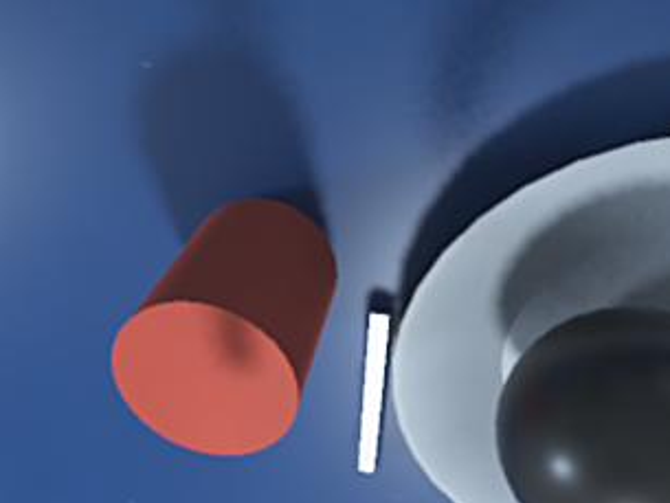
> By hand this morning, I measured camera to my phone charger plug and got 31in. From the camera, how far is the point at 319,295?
Its depth is about 7.2in.
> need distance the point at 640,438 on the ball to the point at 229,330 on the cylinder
About 3.6in apart.
